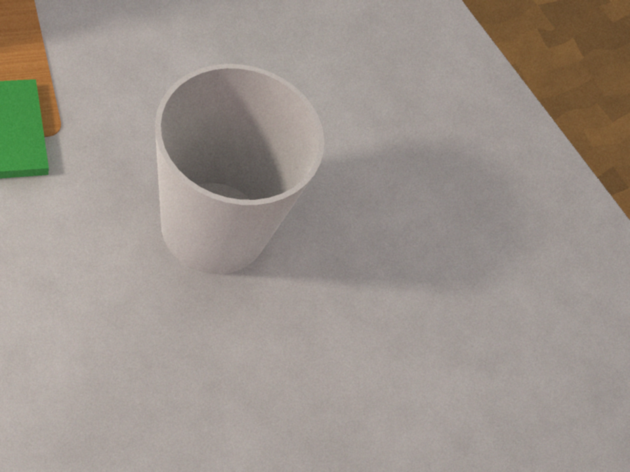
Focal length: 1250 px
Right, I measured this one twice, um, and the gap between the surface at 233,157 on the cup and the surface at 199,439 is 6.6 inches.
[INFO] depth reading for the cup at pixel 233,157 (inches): 28.9
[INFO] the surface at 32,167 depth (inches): 28.6
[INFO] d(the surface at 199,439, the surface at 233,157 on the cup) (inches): 6.6
